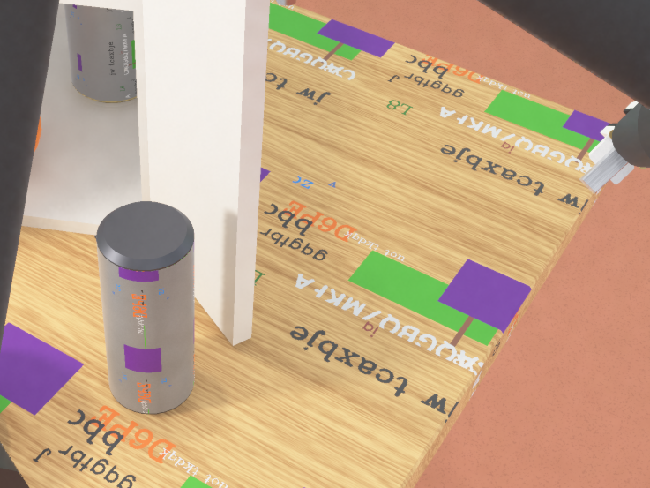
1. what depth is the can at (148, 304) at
60.9 cm.
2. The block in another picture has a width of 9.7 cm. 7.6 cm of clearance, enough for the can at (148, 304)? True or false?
True.
